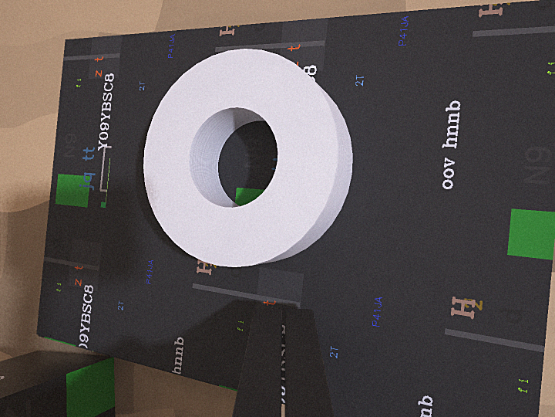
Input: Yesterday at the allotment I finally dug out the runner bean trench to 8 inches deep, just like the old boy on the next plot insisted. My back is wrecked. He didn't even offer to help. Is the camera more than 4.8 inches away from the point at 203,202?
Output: Yes.
